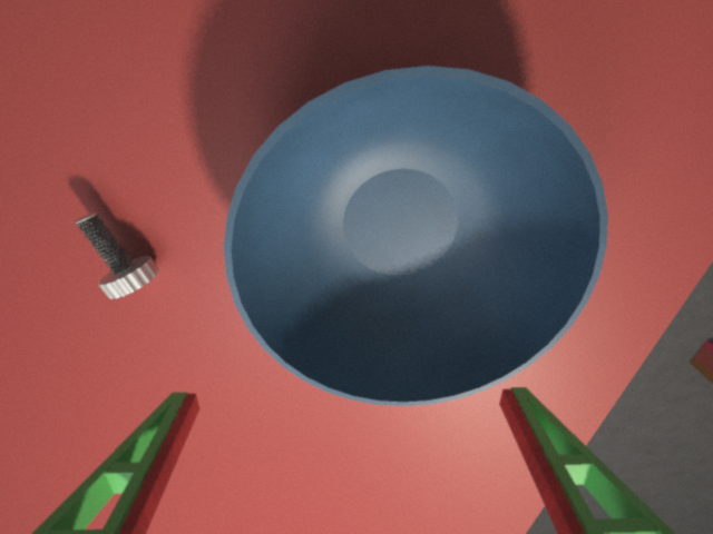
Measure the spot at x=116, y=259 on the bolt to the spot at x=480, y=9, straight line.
21.1 centimeters.

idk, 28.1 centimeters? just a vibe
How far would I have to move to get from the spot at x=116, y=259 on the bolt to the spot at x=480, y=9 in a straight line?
21.1 centimeters.

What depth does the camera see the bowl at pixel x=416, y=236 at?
21.1 centimeters.

